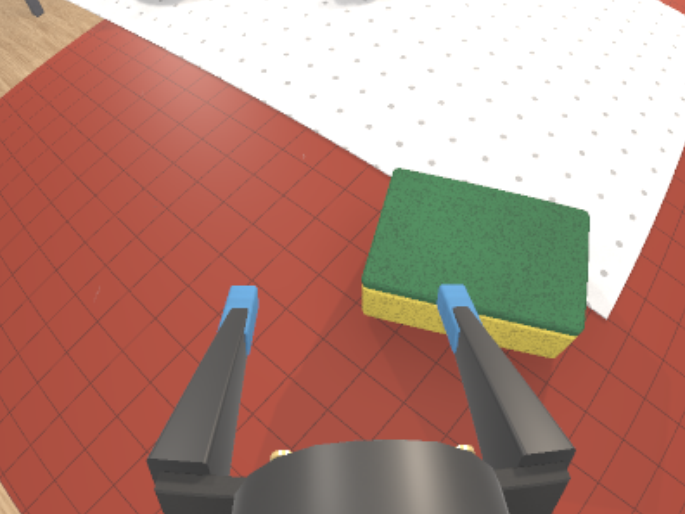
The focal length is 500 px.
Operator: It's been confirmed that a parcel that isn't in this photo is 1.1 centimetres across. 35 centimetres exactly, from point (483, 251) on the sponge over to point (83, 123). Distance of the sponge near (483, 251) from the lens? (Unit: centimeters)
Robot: Depth: 25.9 centimetres.
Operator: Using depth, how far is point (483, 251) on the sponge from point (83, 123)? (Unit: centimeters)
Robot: The stated value is 35 centimetres.
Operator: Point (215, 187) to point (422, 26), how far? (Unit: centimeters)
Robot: It comes to 24.5 centimetres.
